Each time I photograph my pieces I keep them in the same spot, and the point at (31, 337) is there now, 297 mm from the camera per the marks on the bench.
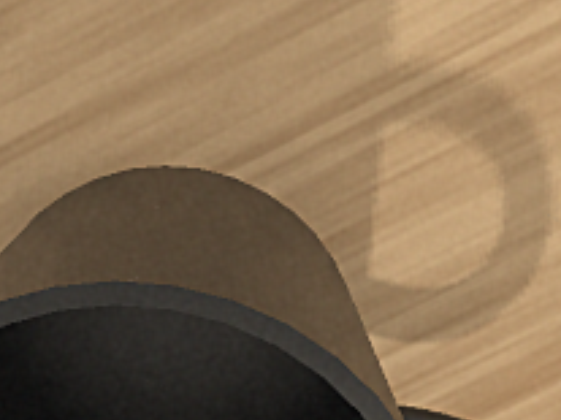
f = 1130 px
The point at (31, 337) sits 297 mm from the camera.
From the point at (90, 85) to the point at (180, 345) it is 73 mm.
